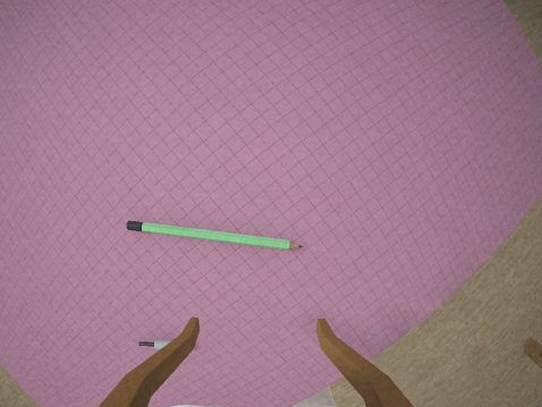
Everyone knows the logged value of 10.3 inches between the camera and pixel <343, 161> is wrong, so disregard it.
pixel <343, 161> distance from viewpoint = 8.4 inches
